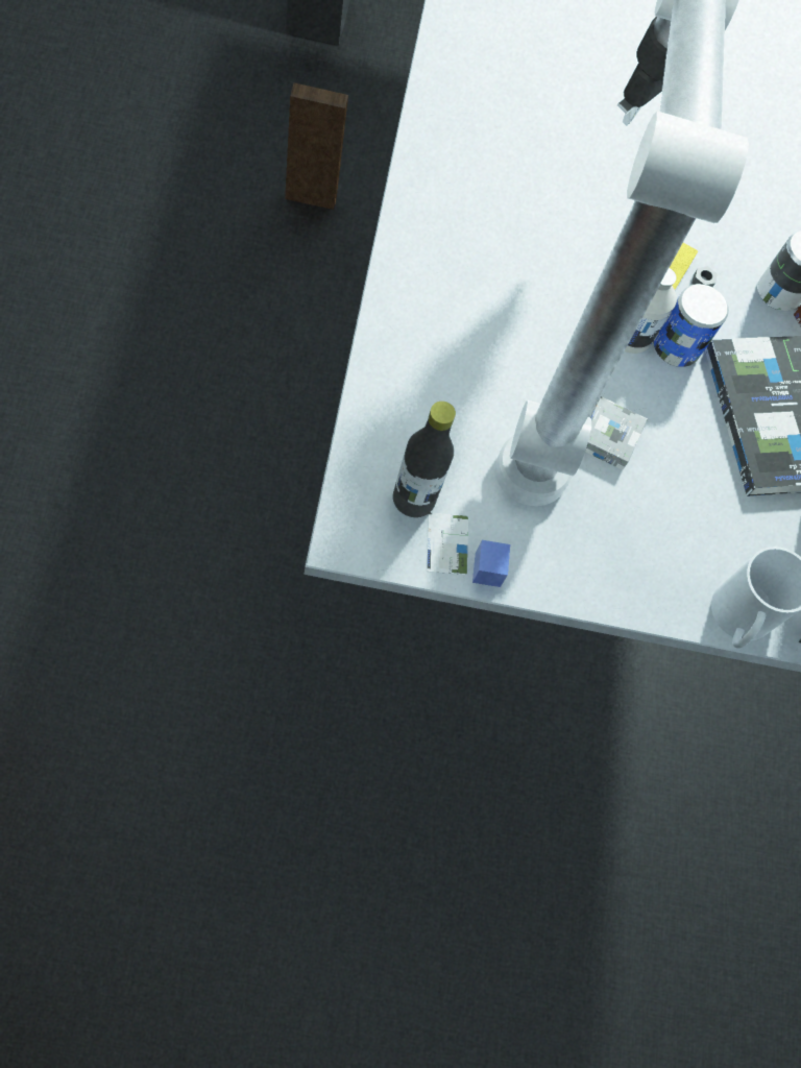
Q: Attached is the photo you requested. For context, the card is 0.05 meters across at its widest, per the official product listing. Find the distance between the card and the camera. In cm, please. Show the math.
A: Physical size: about 5.0 cm (your figure)
Opposite edges: (427, 542), (467, 544)
Size in the image = sqrt((467 - 427)^2 + (544 - 542)^2) = 40 px
Focal length: about 1080 px
Depth = focal length * physical size / size in the image = 1080 * 5.0 / 40 = 135.0 cm
